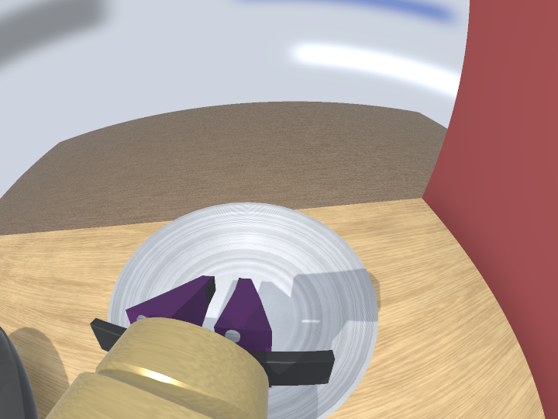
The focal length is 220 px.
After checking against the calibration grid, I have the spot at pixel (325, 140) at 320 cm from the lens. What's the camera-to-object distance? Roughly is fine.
320 cm
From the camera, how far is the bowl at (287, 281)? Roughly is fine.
approx. 23 cm
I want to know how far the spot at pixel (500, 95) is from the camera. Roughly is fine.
approx. 16 cm
